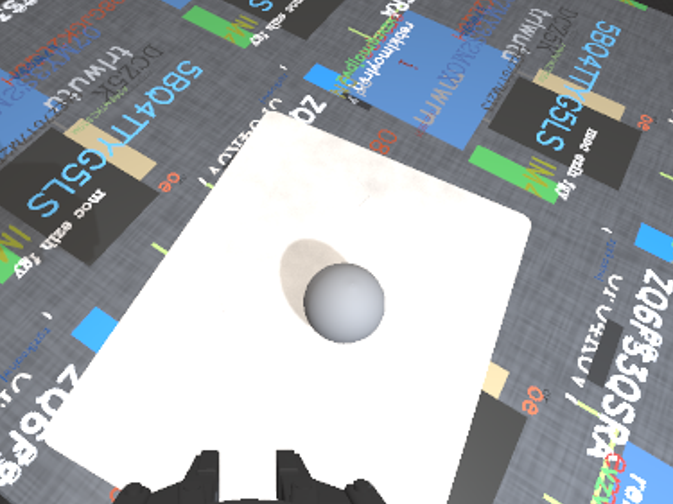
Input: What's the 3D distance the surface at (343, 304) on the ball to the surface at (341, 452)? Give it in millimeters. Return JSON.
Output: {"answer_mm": 100}
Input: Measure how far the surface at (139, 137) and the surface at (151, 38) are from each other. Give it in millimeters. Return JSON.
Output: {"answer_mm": 131}
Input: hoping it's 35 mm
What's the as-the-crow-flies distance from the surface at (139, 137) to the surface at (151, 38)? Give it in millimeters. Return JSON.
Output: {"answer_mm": 131}
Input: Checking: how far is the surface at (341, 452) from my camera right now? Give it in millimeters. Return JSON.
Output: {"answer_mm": 345}
